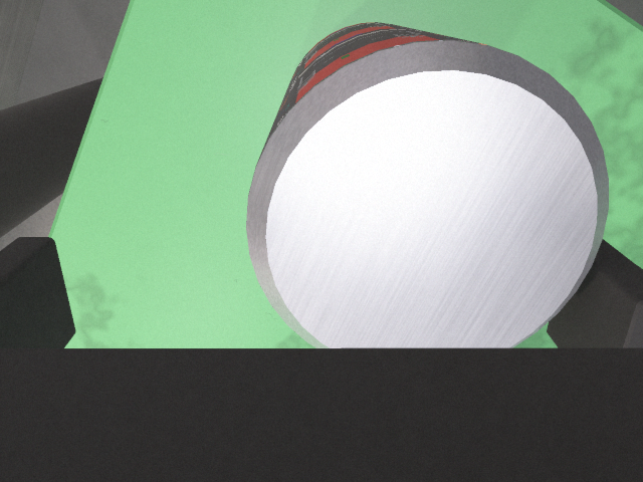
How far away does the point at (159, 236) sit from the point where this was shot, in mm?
222 millimeters
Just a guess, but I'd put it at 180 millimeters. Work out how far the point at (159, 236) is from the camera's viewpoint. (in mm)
222 millimeters
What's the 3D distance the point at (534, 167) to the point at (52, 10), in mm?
871 millimeters
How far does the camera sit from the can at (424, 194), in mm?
85 millimeters
